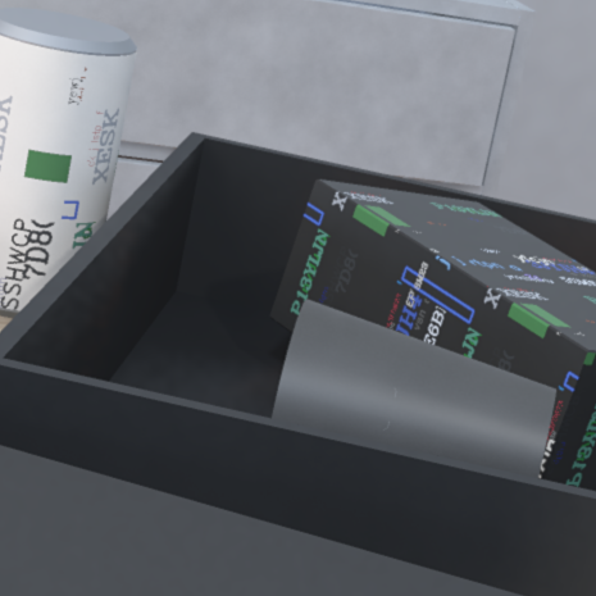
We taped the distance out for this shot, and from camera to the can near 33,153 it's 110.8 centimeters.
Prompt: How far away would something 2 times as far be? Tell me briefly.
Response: Going by the figure you gave, it's 221.6 centimeters.

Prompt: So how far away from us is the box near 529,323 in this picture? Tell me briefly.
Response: That's 99.5 centimeters.

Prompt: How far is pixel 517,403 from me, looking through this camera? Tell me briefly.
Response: It's 91 centimeters away.

